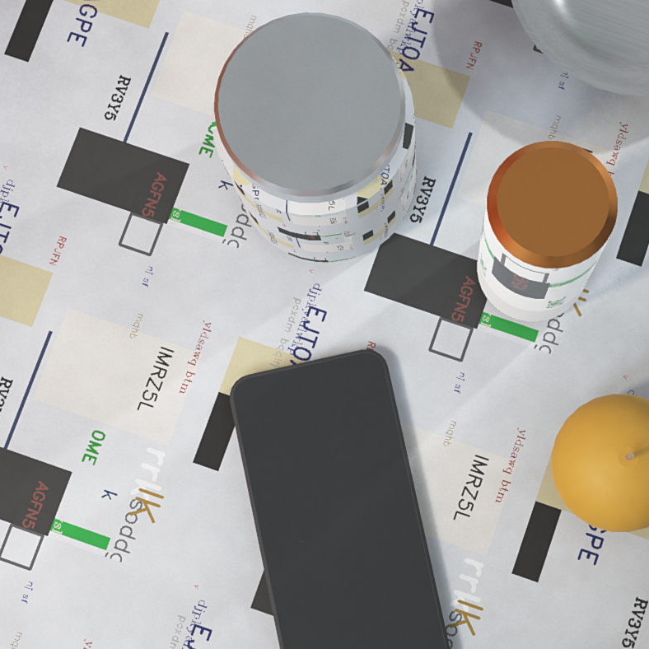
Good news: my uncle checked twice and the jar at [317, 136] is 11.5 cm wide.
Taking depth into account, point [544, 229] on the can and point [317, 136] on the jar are 13.9 cm apart.
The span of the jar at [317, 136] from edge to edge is 11.5 cm.
